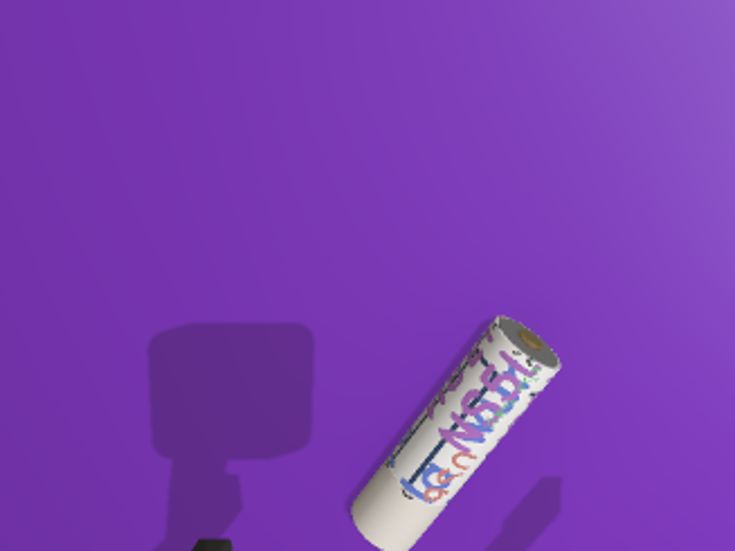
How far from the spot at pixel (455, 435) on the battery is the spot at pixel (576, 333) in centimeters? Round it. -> approximately 4 cm
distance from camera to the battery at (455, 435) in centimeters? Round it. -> approximately 17 cm
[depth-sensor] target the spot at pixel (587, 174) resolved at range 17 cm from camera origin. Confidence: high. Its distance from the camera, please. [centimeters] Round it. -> 17 cm
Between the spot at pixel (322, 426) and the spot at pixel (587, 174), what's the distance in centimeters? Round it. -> approximately 10 cm
